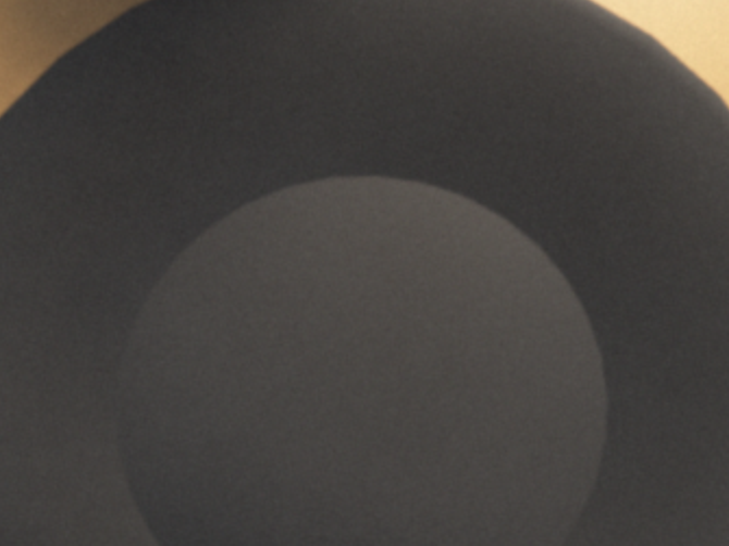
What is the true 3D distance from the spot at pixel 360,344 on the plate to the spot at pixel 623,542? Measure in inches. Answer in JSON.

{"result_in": 2.6}

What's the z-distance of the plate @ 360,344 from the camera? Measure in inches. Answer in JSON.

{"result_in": 7.1}

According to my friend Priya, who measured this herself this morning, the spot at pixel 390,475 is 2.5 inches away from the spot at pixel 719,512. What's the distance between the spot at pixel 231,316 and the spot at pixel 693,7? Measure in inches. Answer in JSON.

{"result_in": 4}

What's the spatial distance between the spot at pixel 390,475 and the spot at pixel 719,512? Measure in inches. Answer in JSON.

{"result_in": 2.5}

